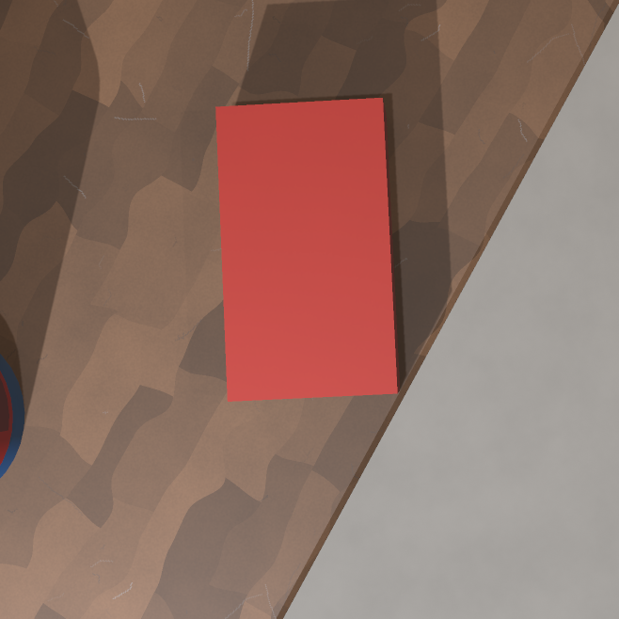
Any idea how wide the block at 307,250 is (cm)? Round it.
5
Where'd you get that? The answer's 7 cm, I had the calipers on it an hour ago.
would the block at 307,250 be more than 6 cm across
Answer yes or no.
yes
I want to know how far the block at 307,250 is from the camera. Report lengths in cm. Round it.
64
